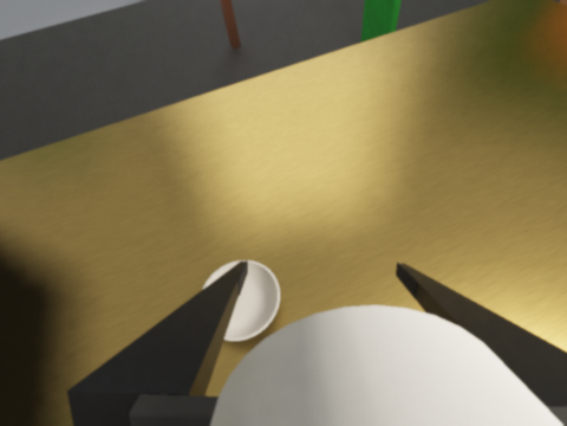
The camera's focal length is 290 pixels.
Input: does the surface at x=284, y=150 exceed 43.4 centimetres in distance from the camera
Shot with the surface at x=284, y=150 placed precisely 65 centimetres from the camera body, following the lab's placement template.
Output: yes
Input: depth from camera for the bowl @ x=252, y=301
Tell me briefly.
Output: That's 44.9 centimetres.
